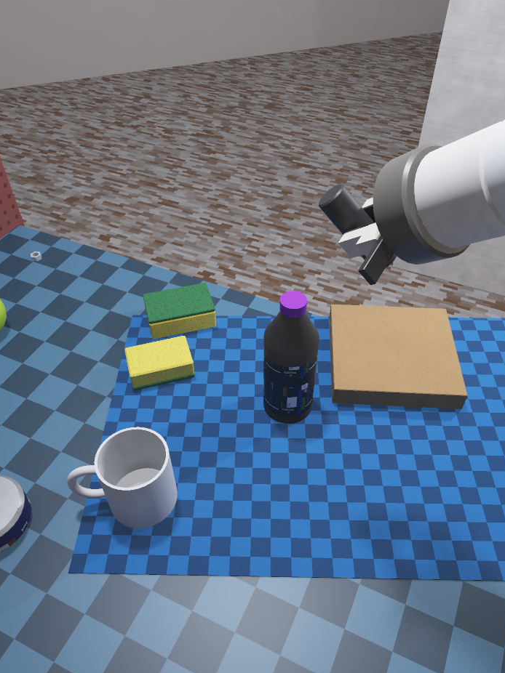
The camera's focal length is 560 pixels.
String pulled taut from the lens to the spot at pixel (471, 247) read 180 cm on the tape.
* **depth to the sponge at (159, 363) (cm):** 70.3
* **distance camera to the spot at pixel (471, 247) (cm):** 180
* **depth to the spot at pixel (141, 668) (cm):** 48.8
